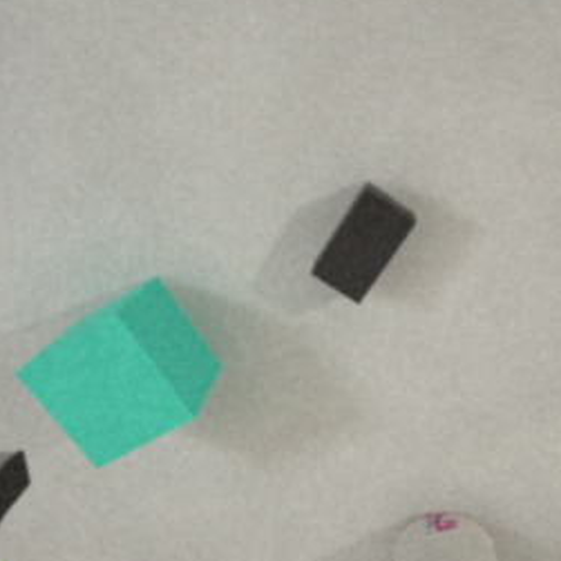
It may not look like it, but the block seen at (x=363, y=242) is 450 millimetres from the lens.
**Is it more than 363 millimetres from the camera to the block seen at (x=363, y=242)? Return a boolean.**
True

